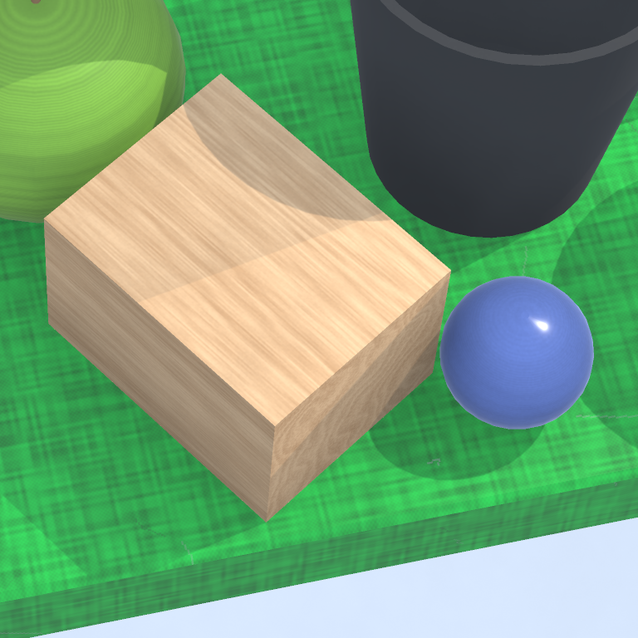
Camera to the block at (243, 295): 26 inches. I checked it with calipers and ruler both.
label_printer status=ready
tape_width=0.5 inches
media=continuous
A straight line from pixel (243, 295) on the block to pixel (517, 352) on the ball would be 2.4 inches long.
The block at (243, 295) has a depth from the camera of 26 inches.
